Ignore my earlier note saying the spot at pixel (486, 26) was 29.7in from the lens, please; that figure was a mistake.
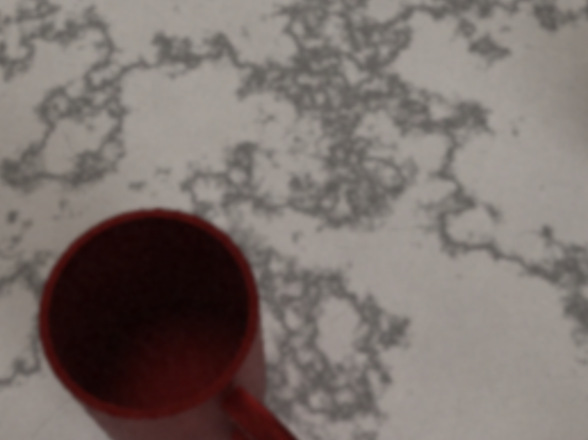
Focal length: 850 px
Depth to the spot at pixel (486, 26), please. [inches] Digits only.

15.1

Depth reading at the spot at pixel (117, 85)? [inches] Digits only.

14.6

